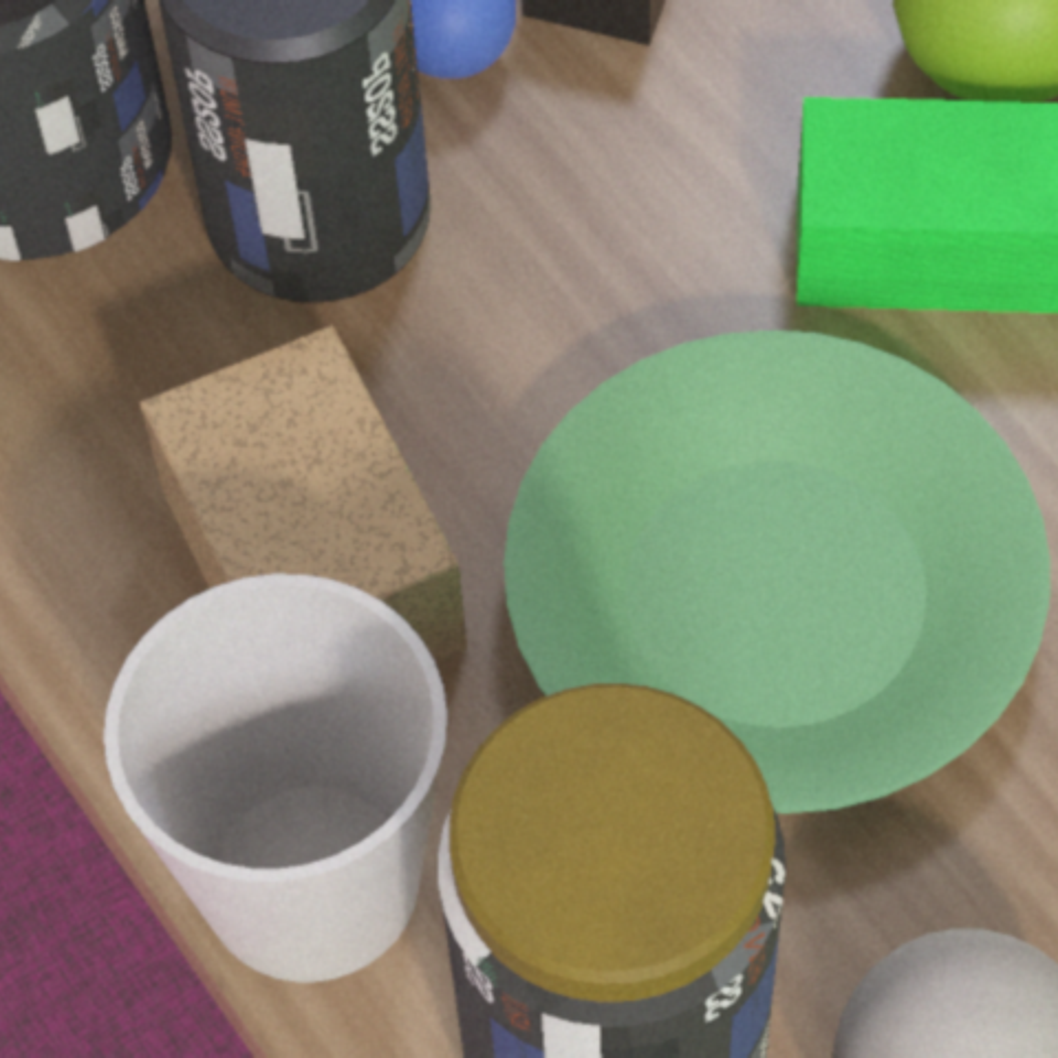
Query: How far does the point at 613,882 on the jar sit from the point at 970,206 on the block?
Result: About 28.6 centimetres.
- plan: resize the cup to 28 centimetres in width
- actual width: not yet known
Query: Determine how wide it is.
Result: About 7.9 centimetres across.
